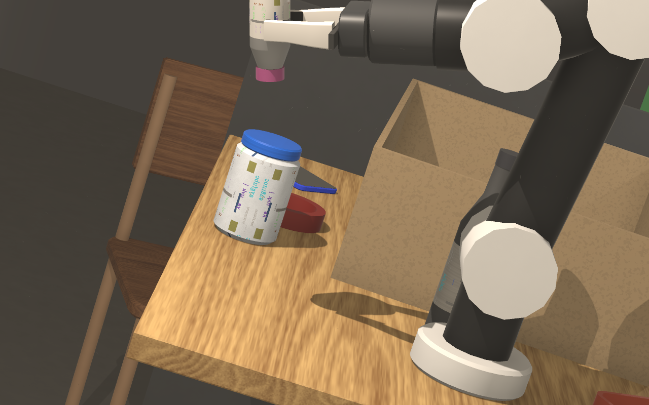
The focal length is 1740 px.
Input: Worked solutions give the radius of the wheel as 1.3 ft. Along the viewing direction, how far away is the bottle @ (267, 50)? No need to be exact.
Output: Roughly 6 ft
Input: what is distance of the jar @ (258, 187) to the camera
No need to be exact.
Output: Roughly 7 ft
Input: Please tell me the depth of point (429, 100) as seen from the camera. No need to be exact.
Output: Roughly 9 ft
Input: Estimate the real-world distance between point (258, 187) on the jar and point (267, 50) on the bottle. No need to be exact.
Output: Roughly 1 ft
